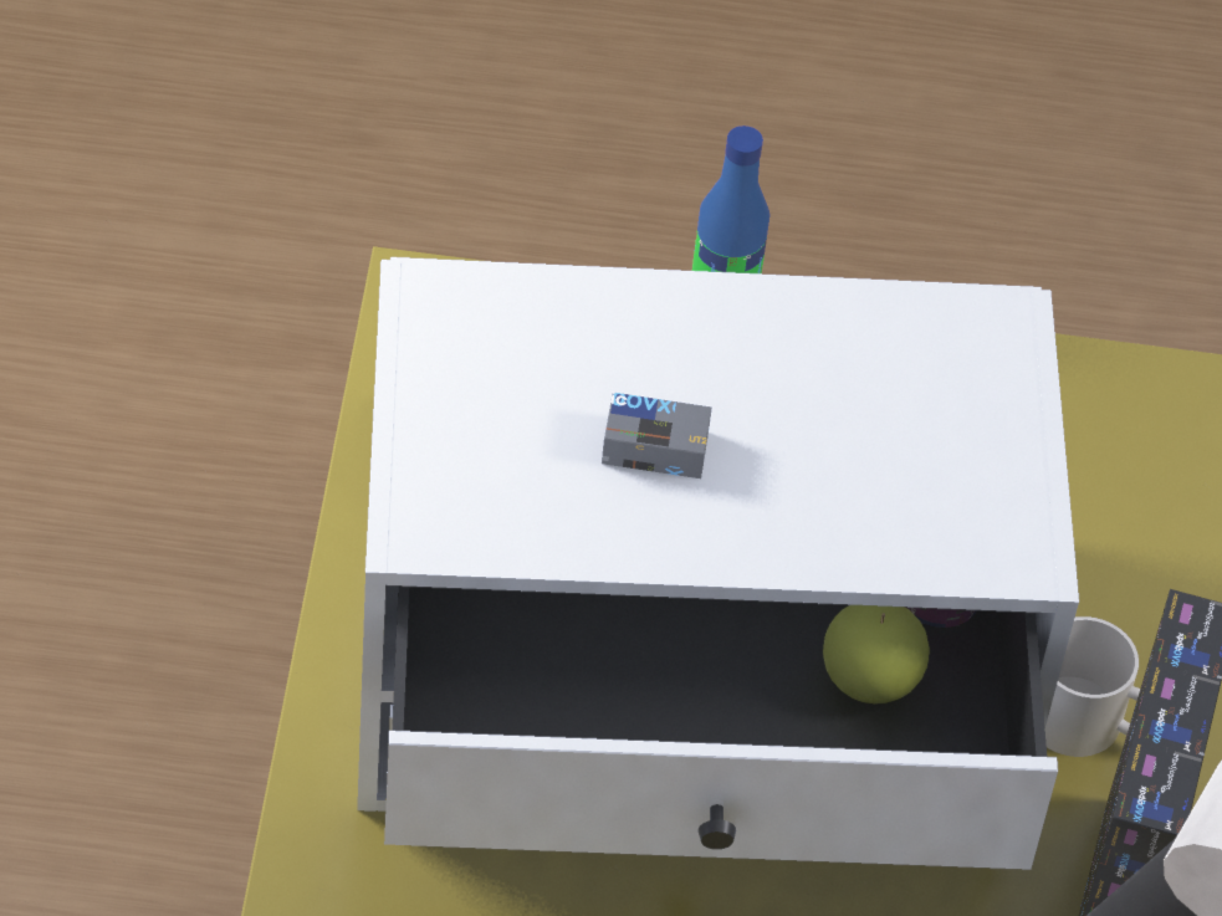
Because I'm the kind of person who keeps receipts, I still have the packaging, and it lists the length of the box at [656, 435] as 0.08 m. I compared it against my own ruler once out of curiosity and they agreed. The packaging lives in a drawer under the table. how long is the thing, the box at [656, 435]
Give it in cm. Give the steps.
Physical size = 8.0 cm (as stated)
No estimate is needed, so the answer is 8.0 cm.
